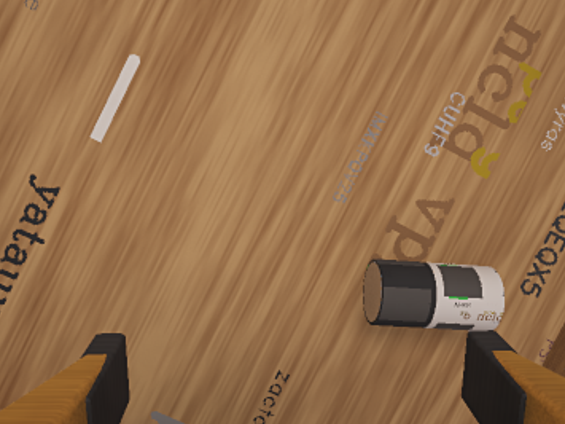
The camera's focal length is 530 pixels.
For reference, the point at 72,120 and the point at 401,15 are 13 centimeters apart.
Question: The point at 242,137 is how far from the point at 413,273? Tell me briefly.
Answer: Straight line: 8 centimeters.

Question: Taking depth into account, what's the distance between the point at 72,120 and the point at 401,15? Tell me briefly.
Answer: 13 centimeters

